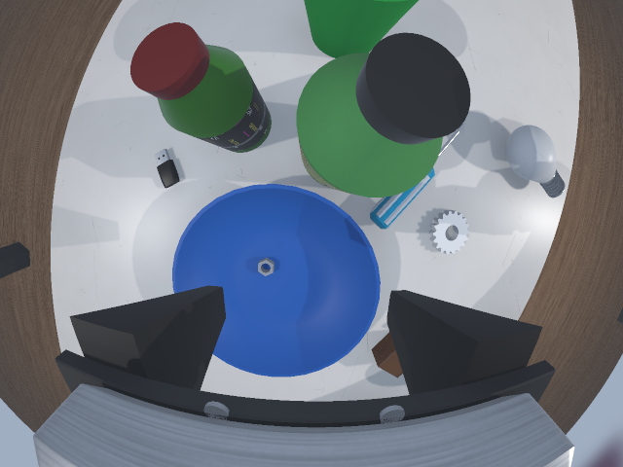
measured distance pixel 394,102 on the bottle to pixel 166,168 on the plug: 20.6 cm
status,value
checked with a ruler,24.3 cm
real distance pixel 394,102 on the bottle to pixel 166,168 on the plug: 24.3 cm
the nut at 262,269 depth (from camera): 25.8 cm
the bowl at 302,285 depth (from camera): 26.8 cm
